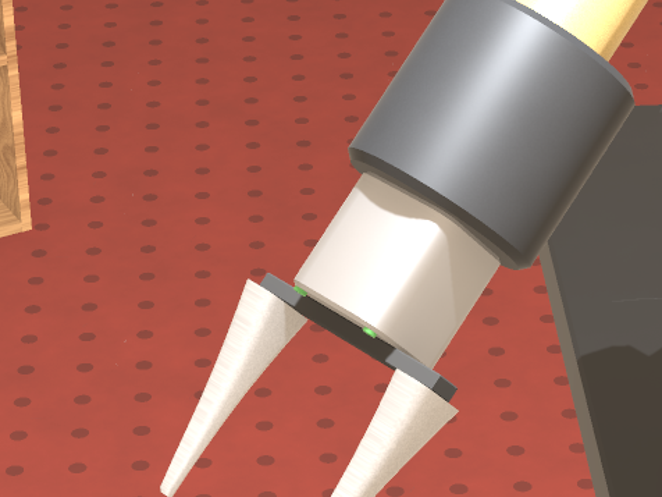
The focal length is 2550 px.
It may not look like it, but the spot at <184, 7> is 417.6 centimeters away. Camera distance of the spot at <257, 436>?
307.4 centimeters.

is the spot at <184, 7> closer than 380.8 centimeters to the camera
No.

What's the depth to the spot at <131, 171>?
367.6 centimeters.

